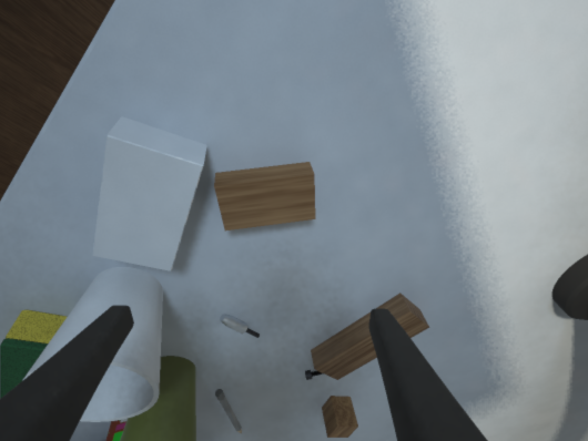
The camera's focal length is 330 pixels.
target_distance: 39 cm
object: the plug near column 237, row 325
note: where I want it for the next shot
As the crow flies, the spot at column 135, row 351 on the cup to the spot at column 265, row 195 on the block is 12 cm.
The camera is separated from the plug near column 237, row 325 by 28 cm.
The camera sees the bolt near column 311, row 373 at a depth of 34 cm.
